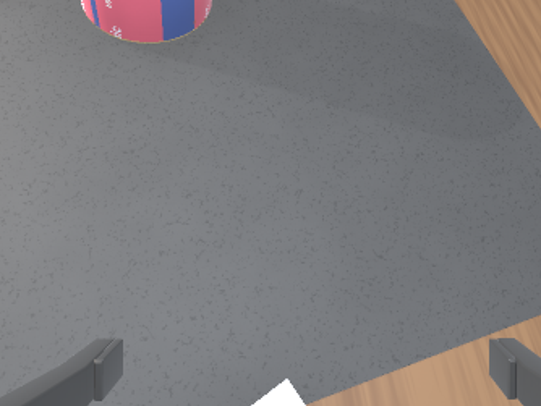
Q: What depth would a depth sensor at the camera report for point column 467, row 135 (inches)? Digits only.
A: 12.8
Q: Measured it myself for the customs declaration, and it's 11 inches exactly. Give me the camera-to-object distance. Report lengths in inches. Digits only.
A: 11
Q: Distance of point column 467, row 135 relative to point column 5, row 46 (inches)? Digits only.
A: 8.7
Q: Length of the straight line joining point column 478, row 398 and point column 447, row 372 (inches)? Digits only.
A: 0.6
